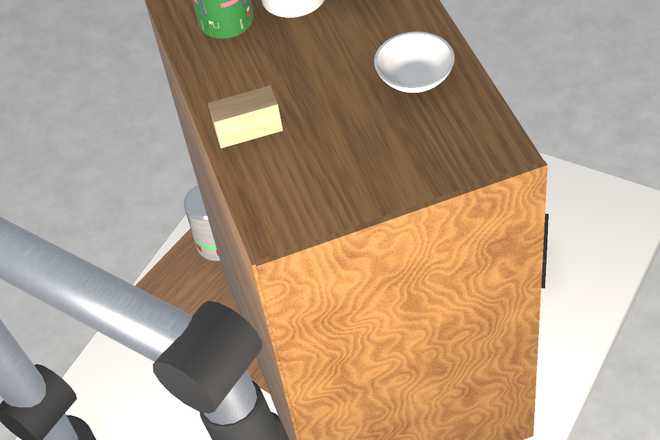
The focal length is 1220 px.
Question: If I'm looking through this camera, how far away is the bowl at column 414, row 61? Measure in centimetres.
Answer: That's 132.4 cm.

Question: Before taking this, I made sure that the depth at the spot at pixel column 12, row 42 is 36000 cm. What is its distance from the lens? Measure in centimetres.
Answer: I think there's been a mix-up: it looks like 337.3 cm, not 36000 cm.

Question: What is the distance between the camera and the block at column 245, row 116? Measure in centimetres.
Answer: It's 125.5 cm away.

